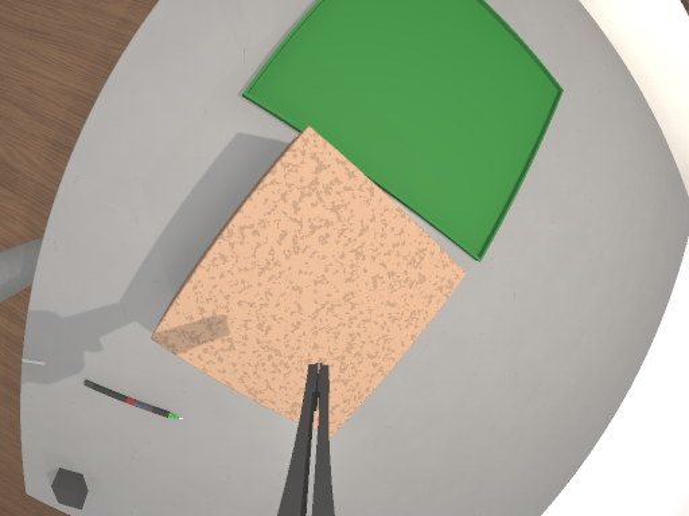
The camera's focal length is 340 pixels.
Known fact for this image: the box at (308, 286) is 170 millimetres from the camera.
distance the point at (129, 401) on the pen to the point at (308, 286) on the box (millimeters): 186
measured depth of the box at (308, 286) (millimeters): 170
